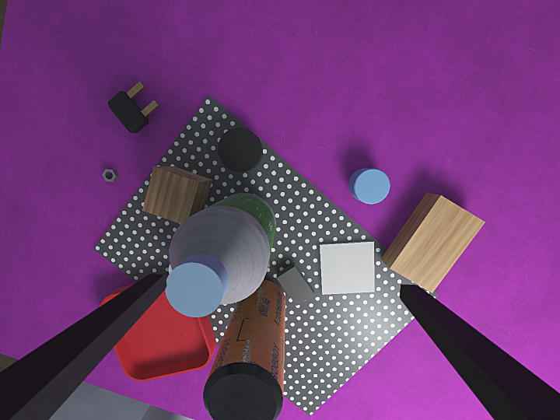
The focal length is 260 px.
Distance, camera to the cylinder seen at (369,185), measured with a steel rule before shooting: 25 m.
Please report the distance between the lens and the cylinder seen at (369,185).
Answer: 25 m can't be right. It looks like about 25 centimeters.
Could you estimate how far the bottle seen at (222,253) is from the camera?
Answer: It's roughly 15 centimeters from the lens.
